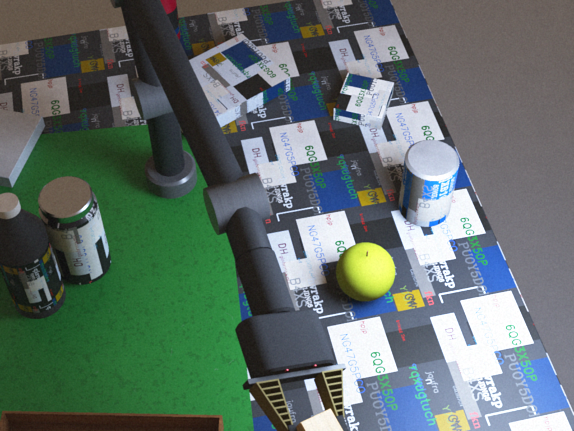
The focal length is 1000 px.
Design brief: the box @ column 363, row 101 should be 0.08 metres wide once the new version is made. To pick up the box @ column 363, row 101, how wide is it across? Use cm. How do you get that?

Distance from the camera ≈ 153.9 cm
Edge pixels: (338, 95), (387, 106)
Size in the image = √((387 - 338)² + (106 - 95)²) = 50 px
Real size = distance from the camera · size in the image / focal length = 153.9 · 50 / 1000 = 7.7 cm
